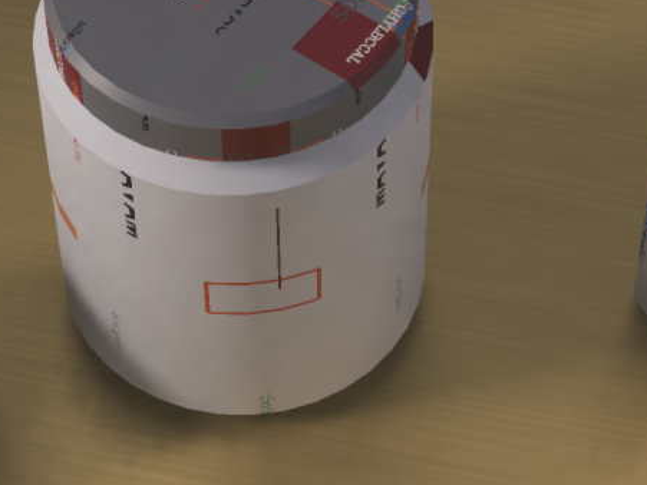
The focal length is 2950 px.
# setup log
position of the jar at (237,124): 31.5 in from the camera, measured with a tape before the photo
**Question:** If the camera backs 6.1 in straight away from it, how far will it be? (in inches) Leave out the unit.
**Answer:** 37.6

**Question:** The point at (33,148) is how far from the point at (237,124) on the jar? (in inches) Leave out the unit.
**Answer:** 7.7

